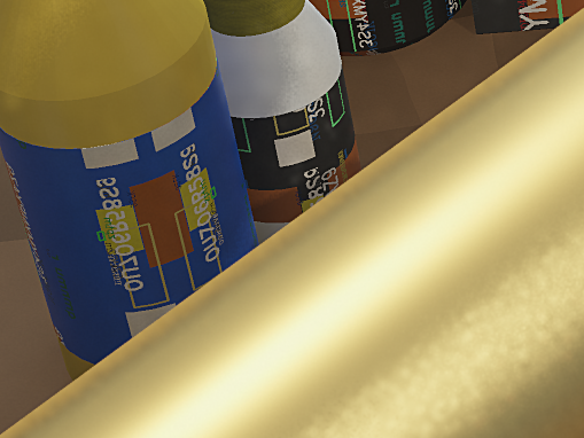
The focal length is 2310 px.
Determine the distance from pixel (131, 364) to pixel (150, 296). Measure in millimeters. 341 millimeters
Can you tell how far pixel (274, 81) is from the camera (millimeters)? 660 millimeters
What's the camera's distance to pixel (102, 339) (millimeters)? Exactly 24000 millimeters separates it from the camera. 24000 millimeters can't be right. It looks like about 644 millimeters.
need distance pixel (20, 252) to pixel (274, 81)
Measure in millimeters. 115 millimeters
